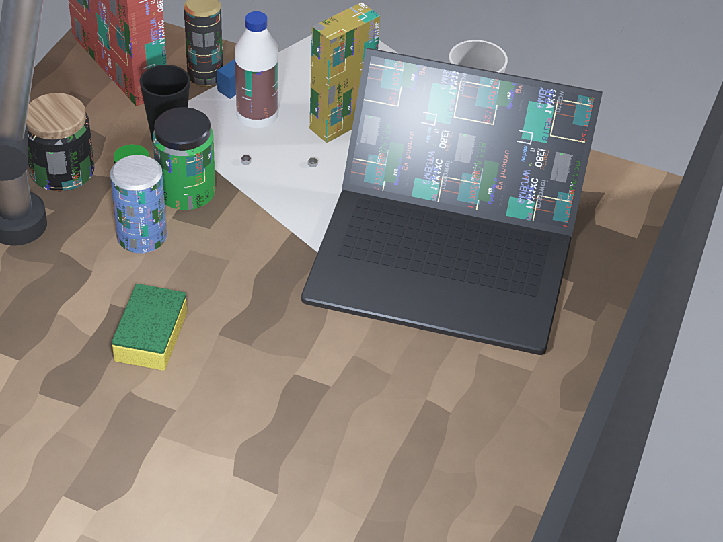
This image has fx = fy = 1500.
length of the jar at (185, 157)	0.5 ft
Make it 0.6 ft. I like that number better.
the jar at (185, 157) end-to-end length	0.5 ft
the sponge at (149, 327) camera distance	6 ft
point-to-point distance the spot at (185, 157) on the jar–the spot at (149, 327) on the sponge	0.8 ft
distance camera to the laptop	6.6 ft
